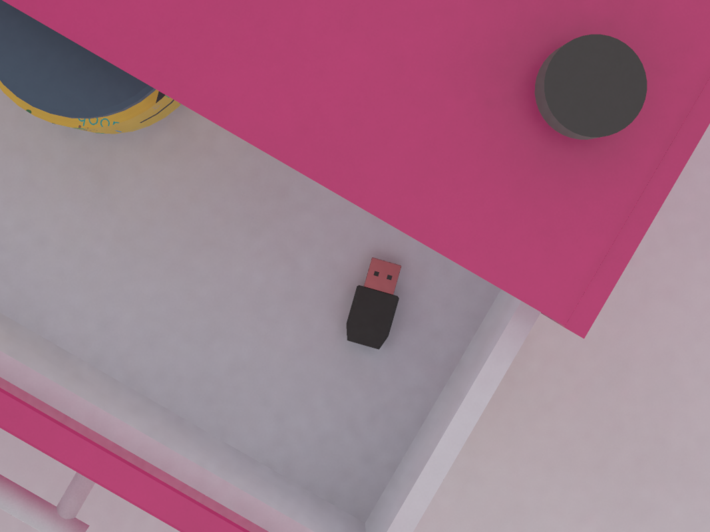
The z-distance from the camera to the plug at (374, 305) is 961mm.
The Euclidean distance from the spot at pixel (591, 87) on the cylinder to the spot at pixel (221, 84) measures 126mm.
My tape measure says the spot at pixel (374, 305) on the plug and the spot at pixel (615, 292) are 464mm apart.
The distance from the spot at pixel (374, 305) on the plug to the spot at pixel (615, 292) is 464mm.
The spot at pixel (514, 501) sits 1406mm from the camera.
